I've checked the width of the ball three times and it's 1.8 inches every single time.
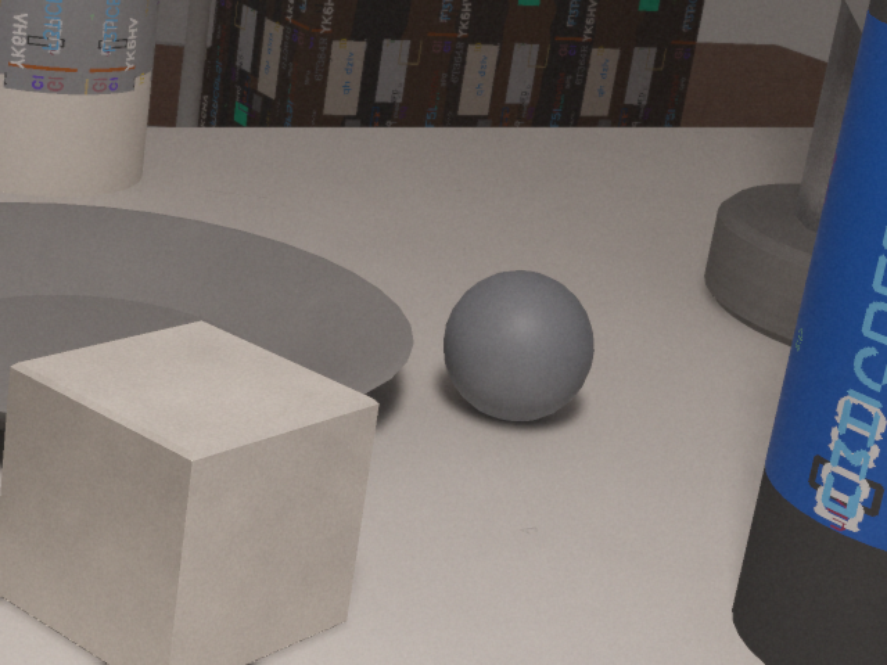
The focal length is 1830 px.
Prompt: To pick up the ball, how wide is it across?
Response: 1.8 inches.

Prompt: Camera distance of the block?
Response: 14.8 inches.

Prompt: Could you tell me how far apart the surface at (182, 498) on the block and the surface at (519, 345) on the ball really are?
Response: 7.4 inches.

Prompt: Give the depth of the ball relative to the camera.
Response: 21.5 inches.

